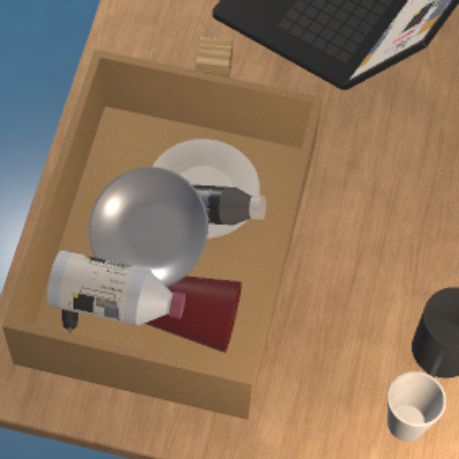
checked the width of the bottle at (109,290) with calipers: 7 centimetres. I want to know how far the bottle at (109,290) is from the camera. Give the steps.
True size: about 7.0 cm (as stated)
Edge pixels: (110, 319), (123, 264)
Size in the image = sqrt((123 - 110)^2 + (319 - 264)^2) = 57 px
Focal length: about 1400 px
Distance from the camera = focal length * true size / size in the image = 1400 * 7.0 / 57 = 171.9 cm
